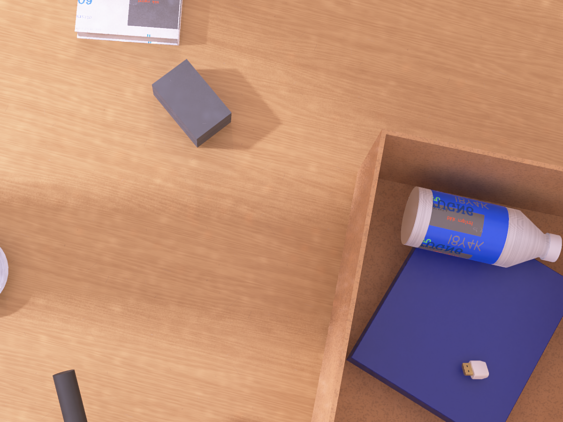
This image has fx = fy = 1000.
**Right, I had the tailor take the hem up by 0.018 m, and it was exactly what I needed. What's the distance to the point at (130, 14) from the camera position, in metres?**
1.164 m from the camera.

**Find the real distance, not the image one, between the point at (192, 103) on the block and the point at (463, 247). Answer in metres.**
About 0.343 m, straight-line.

